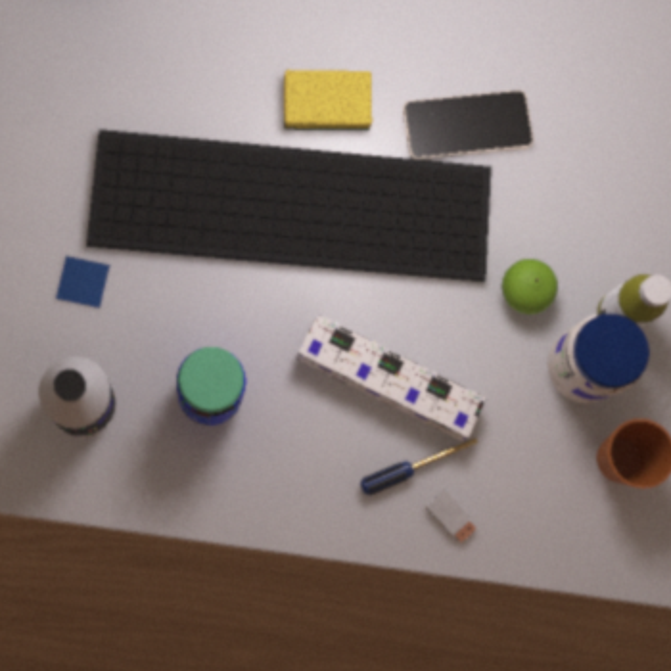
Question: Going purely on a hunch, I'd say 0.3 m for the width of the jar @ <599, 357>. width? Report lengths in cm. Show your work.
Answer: Distance ≈ 142.5 cm
Edge pixels: (581, 323), (615, 392)
Span in pixels = √((615 − 581)² + (392 − 323)²) = 77 px
Focal length ≈ 1410 px
Physical span = distance × span in pixels ÷ focal length = 142.5 × 77 ÷ 1410 = 7.8 cm
